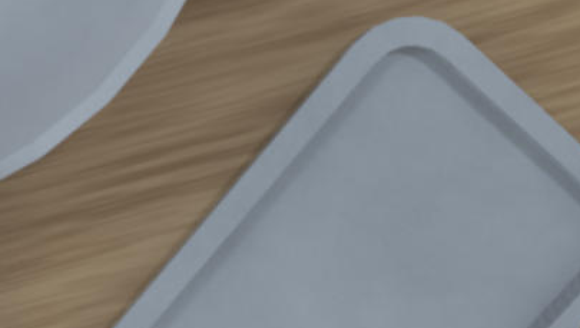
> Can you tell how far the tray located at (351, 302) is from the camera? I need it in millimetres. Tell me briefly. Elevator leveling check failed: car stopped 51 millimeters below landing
Approximately 212 millimeters.
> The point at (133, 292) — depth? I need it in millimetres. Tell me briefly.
About 214 millimeters from the camera.
